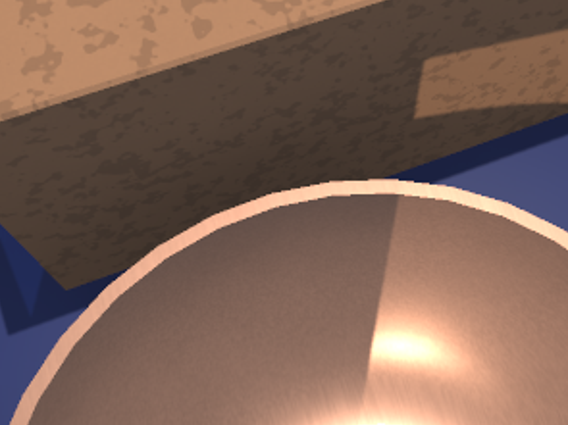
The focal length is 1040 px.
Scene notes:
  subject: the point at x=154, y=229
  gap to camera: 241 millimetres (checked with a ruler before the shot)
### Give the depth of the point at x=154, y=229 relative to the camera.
241 millimetres.

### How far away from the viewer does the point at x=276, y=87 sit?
~200 millimetres.

